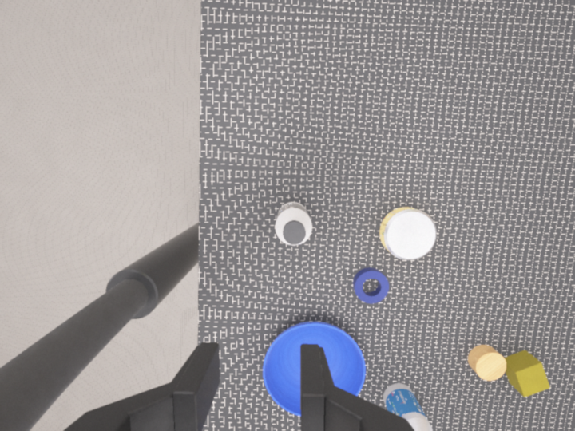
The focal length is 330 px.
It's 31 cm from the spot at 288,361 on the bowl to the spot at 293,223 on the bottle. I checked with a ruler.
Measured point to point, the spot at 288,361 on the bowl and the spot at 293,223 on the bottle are 31 cm apart.
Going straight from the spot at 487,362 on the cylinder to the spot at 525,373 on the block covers 6 cm.
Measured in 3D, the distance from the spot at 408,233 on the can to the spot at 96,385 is 175 cm.
